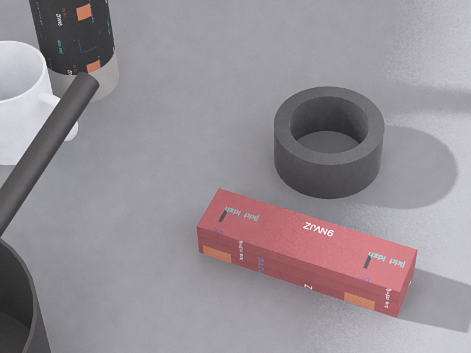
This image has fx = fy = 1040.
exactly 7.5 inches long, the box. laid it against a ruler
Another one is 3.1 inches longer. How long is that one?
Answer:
10.6 inches
